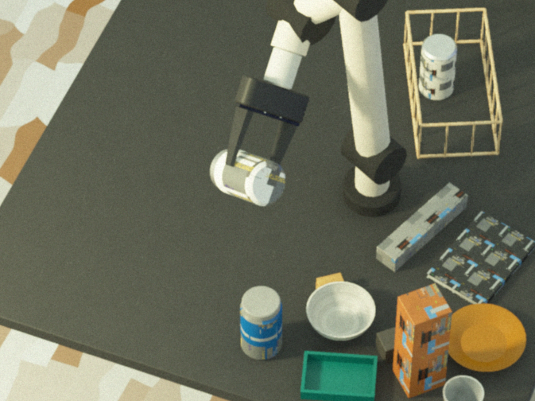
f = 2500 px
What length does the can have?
roughly 0.13 m
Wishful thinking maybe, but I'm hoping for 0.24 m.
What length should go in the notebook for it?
roughly 0.13 m
